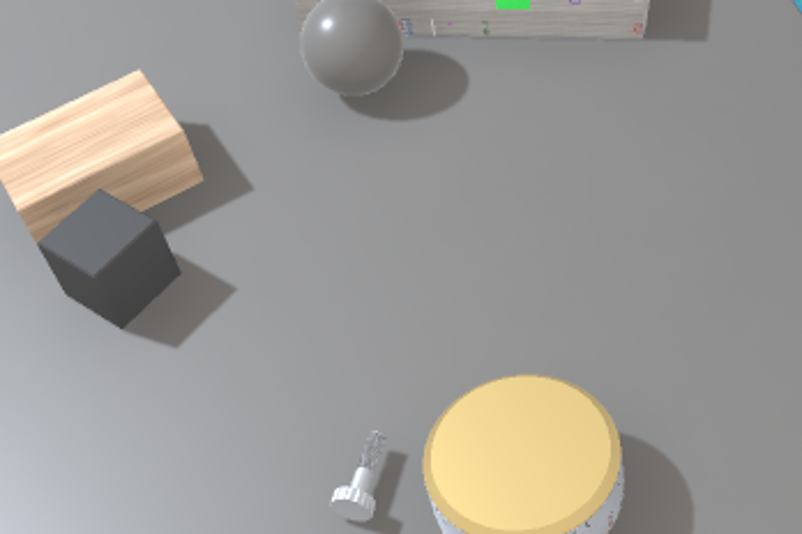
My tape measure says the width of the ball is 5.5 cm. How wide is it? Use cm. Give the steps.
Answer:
Physical span = 5.5 cm (your figure)
Answer: 5.5 cm
